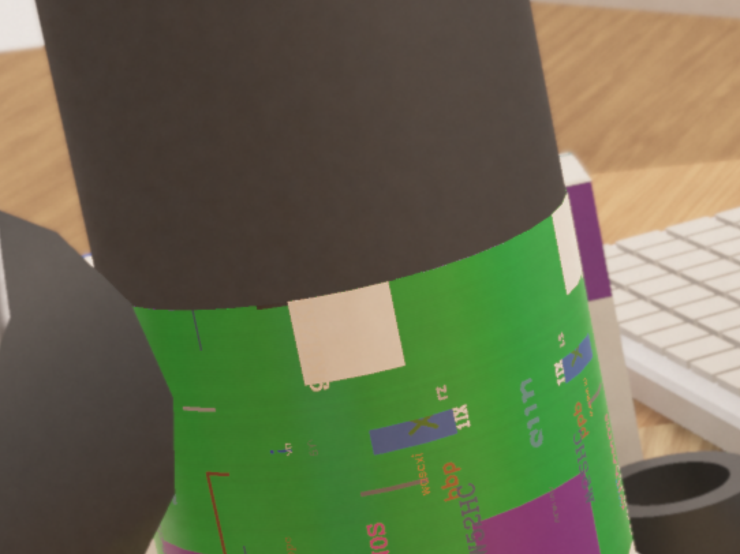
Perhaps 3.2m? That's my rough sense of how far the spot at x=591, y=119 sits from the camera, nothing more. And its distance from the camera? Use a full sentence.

The distance from the camera to the spot at x=591, y=119 is 4.409m.

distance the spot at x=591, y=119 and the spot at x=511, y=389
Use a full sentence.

In the real scene, the spot at x=591, y=119 and the spot at x=511, y=389 are separated by 3.883m, point to point.

